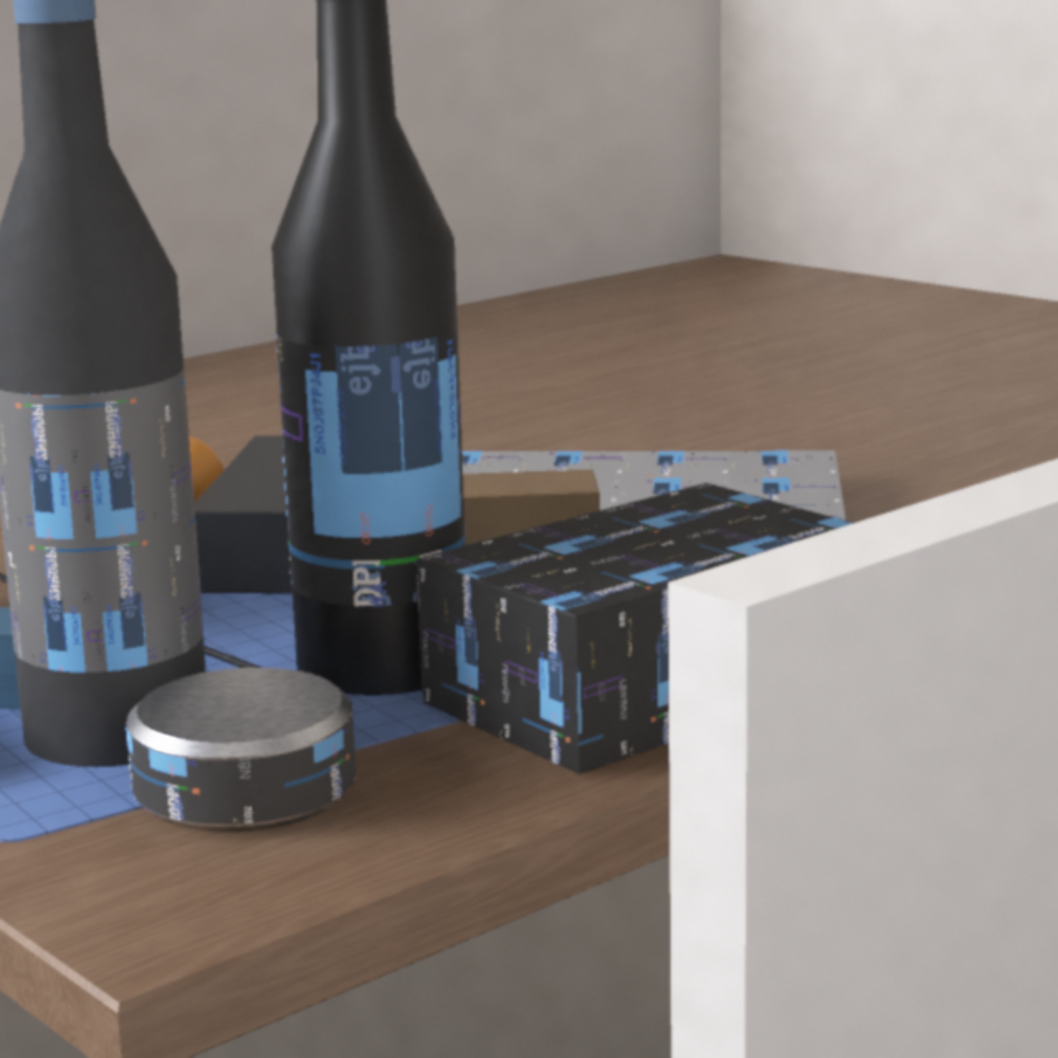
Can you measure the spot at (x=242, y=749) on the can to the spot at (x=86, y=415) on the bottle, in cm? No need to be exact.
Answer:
around 14 centimetres
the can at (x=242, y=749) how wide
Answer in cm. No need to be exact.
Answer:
around 8 centimetres
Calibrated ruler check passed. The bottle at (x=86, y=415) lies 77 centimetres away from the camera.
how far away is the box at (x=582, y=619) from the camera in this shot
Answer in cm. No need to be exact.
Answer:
around 77 centimetres
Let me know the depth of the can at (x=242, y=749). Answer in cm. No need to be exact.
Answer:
around 74 centimetres
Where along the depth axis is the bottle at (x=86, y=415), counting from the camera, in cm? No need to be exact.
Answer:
77 centimetres
